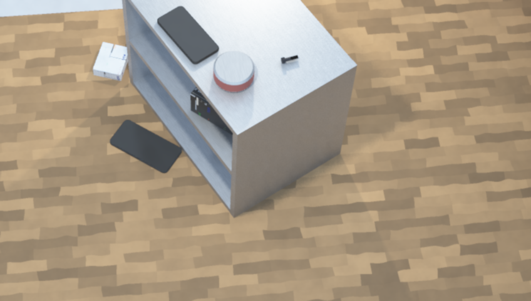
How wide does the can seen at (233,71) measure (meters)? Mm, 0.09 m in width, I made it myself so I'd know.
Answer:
0.09 m.
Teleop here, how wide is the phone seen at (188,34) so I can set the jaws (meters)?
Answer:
About 0.07 m.
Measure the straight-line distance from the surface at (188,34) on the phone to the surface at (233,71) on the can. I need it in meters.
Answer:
About 0.16 m.
